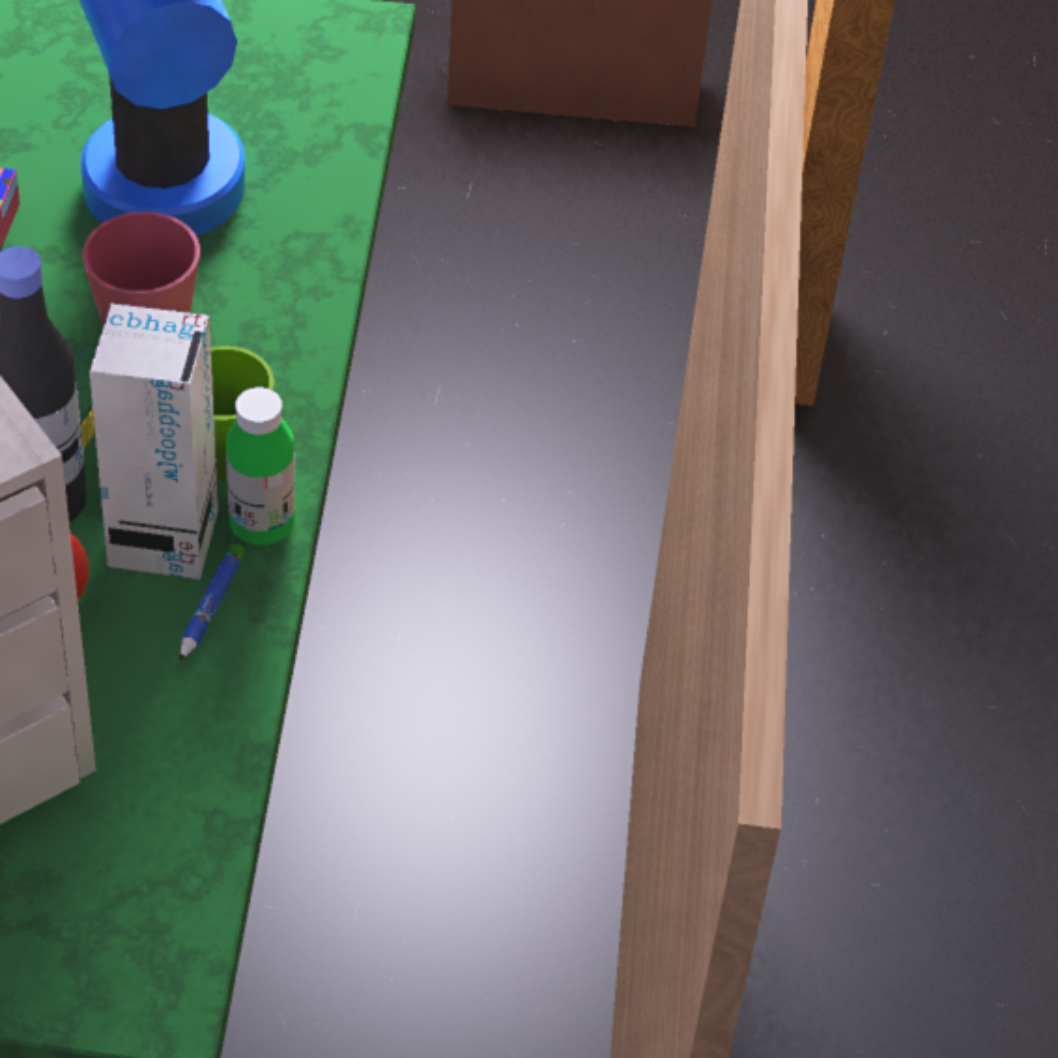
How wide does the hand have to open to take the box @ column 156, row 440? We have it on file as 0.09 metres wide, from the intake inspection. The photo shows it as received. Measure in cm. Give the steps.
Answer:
Real span = 9.0 cm (as stated)
No estimate is needed, so the answer is 9.0 cm.
